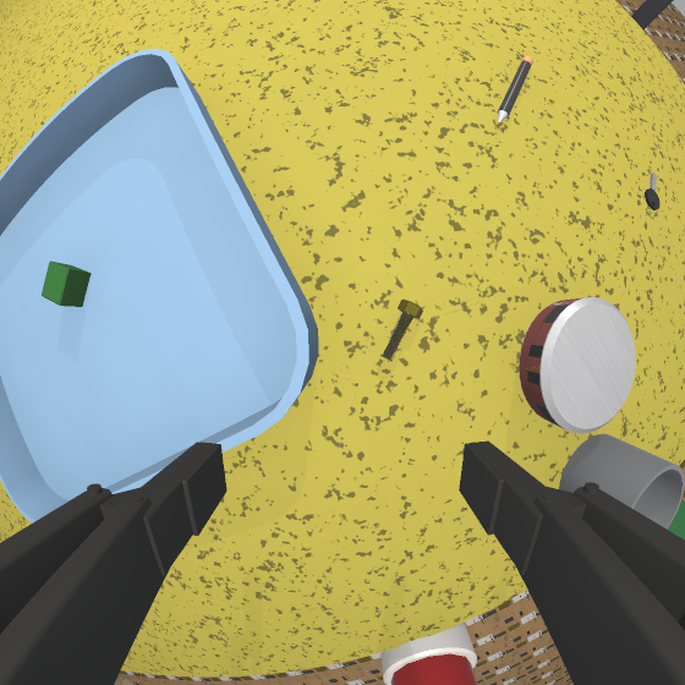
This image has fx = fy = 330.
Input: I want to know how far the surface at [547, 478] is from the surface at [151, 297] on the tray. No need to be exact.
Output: 12 in
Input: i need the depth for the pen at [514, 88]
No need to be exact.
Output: 7 in
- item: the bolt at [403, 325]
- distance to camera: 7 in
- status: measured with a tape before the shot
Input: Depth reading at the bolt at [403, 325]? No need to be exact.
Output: 7 in
